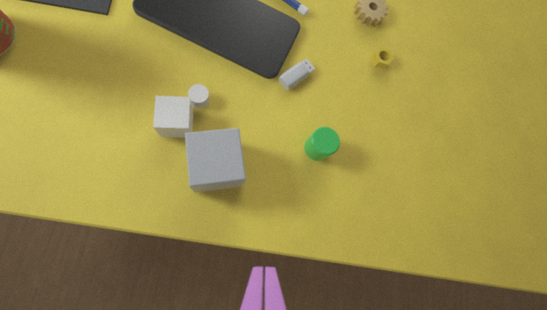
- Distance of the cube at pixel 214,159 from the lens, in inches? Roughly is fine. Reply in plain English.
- It's 9 inches away.
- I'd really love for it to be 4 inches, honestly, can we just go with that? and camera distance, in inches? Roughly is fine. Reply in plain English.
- The camera is 9 inches from the cube at pixel 214,159.
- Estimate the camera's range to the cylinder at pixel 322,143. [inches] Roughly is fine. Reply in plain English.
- Approximately 10 inches.
